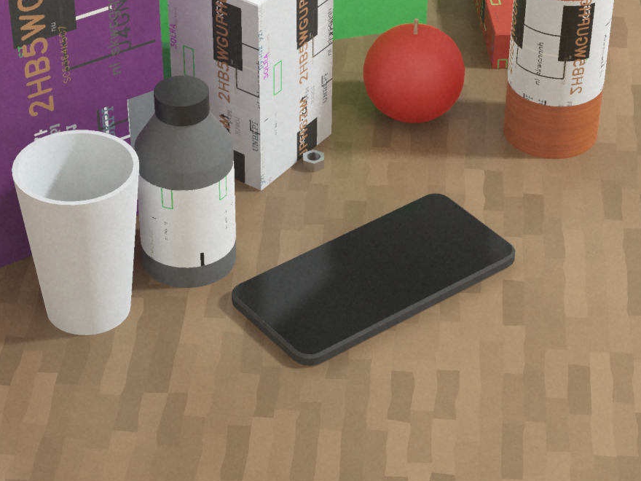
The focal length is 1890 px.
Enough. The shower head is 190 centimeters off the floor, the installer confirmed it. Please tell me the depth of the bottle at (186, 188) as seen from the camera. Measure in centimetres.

~103.8 centimetres.

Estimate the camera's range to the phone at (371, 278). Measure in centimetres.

~107.7 centimetres.

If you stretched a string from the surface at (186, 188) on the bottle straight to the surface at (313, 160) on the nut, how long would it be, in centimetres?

~14.8 centimetres.

